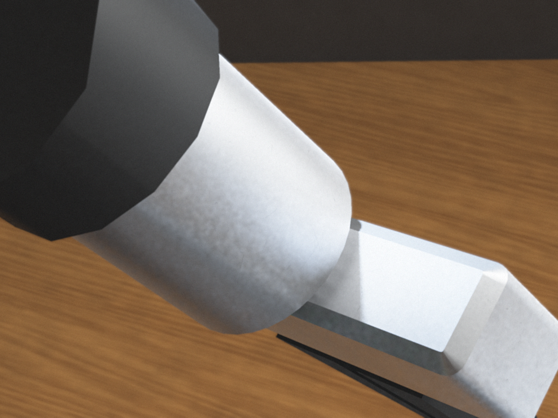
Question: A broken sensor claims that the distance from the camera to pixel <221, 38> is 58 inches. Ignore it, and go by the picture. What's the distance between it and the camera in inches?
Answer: 113

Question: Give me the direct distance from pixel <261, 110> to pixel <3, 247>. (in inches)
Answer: 86

